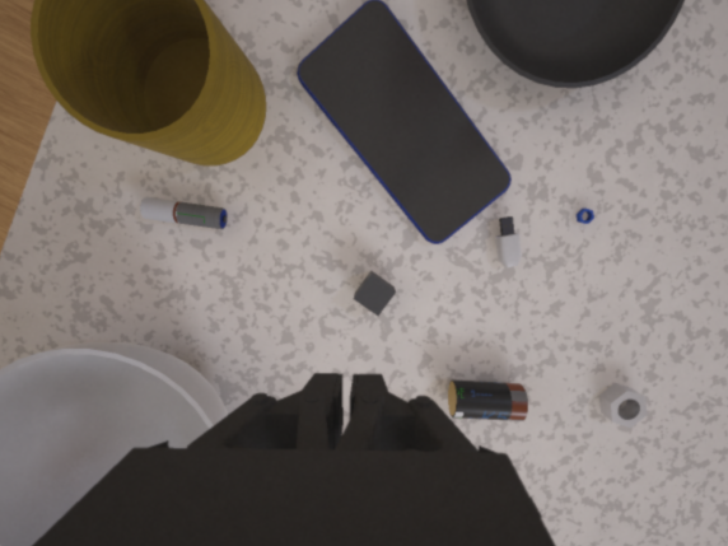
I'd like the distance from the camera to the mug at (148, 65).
~9.1 inches

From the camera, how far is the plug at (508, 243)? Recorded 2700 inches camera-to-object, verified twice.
It looks closer to 9.4 inches, so I'd double-check that 2700 inches.

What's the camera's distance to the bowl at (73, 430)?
~10.2 inches

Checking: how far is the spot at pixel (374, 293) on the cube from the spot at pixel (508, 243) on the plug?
~3.8 inches

